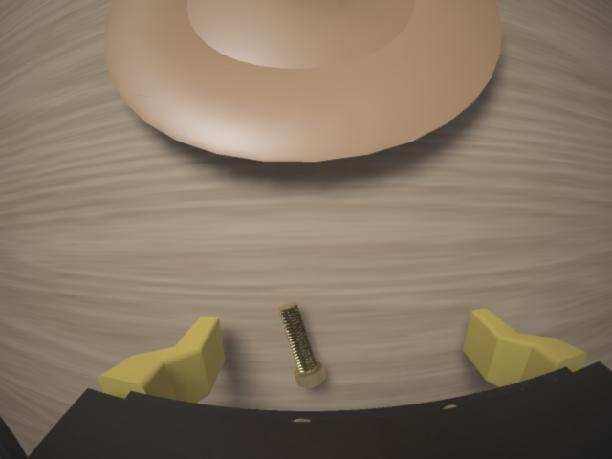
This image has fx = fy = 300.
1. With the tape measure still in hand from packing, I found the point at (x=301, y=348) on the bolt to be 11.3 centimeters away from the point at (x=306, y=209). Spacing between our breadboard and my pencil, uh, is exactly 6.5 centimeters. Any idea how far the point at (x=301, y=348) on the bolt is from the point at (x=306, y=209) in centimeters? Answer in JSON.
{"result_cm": 11.3}
